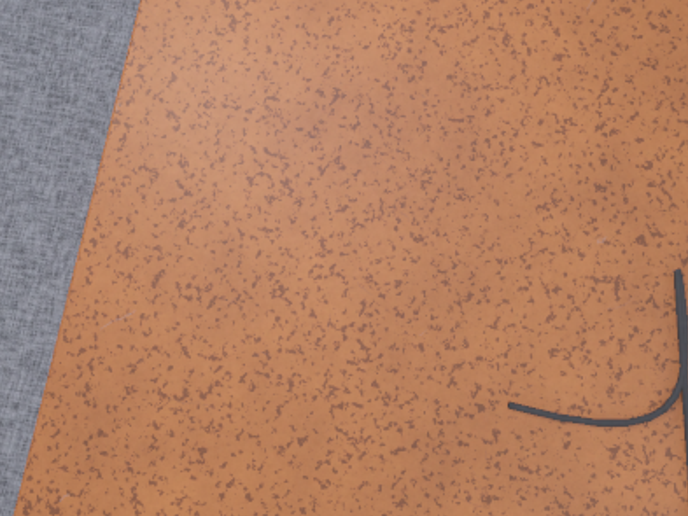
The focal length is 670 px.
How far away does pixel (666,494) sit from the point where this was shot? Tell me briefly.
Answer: About 31 centimetres from the camera.
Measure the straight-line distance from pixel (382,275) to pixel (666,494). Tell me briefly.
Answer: Somewhere around 16 centimetres.
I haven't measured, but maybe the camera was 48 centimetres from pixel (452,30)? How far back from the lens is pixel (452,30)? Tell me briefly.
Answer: It's about 33 centimetres away.
